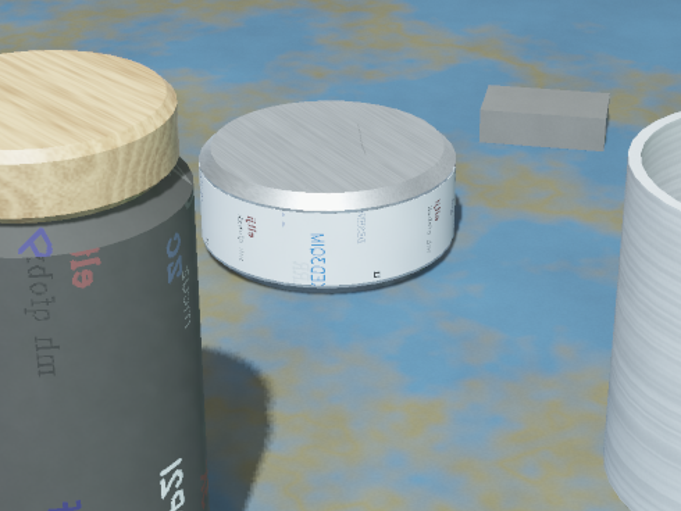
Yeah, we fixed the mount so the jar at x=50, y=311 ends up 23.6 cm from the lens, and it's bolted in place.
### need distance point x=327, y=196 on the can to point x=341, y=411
5.9 cm.

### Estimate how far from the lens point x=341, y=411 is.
34.7 cm.

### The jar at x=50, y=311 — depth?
23.6 cm.

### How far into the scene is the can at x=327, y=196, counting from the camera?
38.1 cm.

